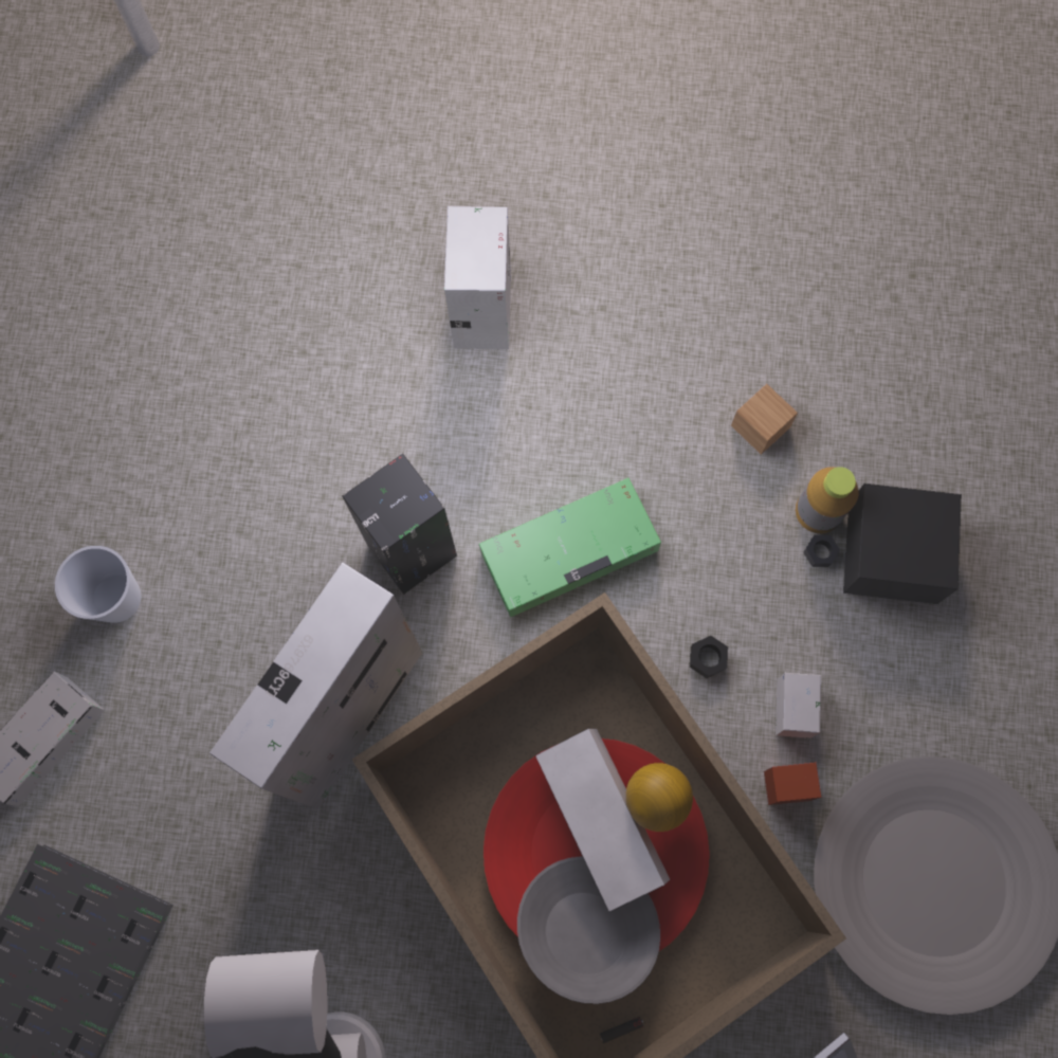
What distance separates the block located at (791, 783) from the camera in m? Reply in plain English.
1.33 m from the camera.
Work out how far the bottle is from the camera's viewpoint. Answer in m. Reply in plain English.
The depth is 1.37 m.
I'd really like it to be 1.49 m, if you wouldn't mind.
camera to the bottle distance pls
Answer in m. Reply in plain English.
The camera is 1.37 m from the bottle.
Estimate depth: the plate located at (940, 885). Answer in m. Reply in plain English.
Depth: 1.35 m.
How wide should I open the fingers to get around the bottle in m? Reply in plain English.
Approximately 0.05 m.
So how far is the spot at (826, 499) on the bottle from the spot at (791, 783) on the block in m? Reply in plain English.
They're about 0.3 m apart.
